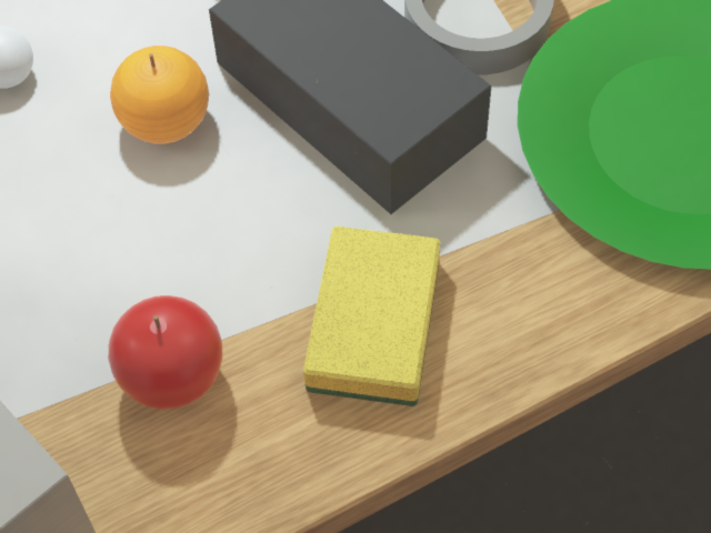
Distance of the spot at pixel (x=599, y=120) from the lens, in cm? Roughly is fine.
91
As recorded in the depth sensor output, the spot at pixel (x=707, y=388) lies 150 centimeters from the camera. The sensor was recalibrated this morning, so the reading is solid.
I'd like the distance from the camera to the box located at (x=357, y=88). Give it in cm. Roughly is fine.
87
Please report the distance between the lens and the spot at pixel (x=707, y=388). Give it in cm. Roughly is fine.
150
